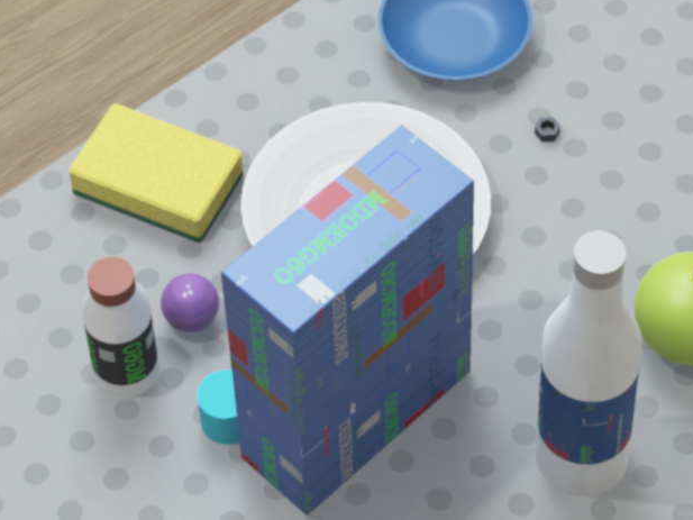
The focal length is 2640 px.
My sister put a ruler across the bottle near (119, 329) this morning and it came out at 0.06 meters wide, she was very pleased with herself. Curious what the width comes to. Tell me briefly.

0.06 meters wide.

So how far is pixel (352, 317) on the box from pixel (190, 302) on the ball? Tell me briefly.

0.29 meters

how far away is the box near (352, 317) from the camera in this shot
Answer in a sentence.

That's 2.18 meters.

